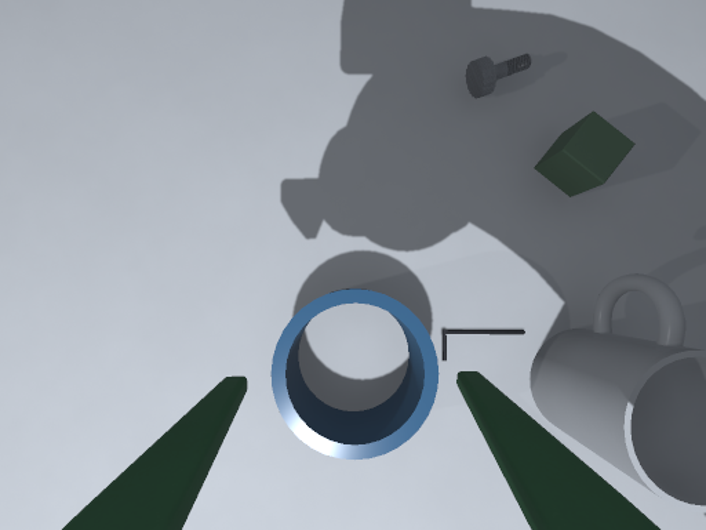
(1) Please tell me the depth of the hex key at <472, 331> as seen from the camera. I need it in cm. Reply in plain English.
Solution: It's about 23 centimetres away.
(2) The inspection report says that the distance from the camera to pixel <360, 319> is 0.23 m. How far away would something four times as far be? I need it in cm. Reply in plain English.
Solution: That comes to 92 centimetres.
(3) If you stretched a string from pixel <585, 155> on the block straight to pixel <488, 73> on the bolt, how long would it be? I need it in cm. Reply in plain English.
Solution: It comes to 8 centimetres.
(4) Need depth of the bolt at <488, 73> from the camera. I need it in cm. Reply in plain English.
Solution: 21.8 centimetres.
